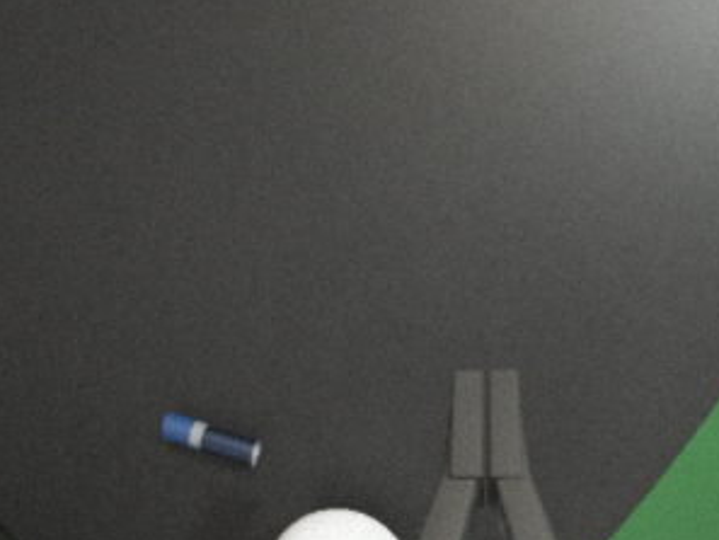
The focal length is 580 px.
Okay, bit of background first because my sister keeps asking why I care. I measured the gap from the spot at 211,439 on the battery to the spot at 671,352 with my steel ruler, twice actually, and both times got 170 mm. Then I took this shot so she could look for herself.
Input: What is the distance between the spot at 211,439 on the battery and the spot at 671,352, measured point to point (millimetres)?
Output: 170 mm
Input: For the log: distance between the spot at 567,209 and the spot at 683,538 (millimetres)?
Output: About 753 mm
